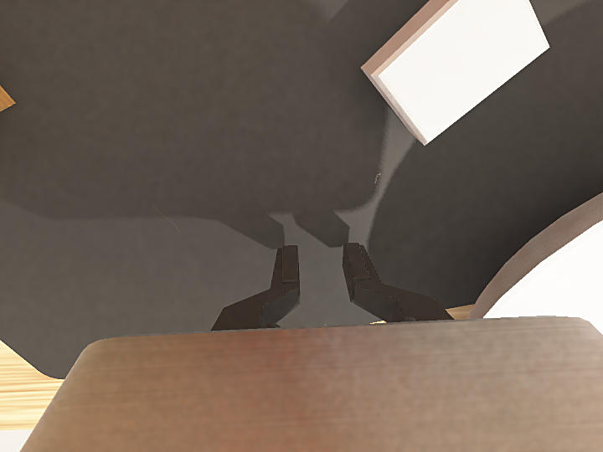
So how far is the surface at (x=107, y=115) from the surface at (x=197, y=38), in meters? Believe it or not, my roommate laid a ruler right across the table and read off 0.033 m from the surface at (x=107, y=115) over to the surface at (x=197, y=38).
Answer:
0.033
